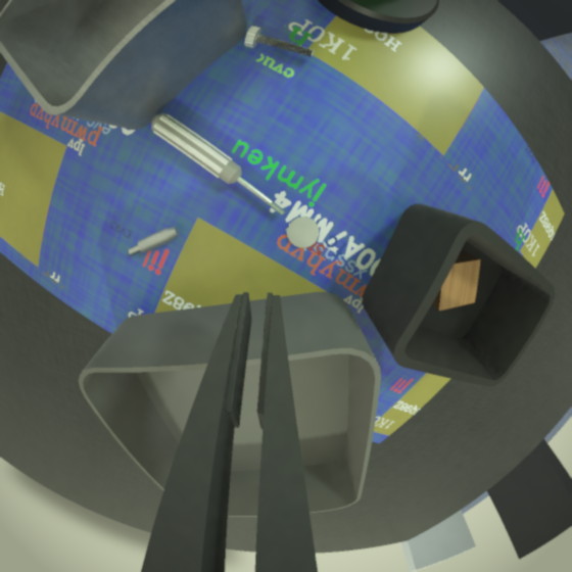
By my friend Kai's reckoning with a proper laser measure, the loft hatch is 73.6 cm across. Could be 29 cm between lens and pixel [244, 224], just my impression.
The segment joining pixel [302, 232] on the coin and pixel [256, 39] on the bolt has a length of 12.6 cm.
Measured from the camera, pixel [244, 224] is 16.6 cm away.
